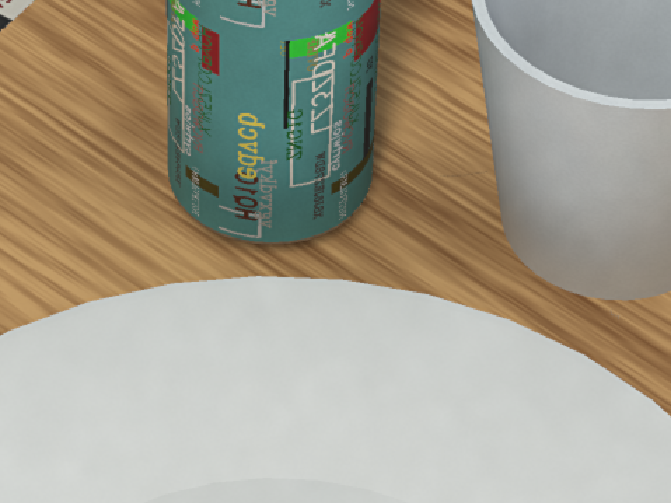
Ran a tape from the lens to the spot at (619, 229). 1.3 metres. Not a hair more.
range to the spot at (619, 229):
1.3 metres
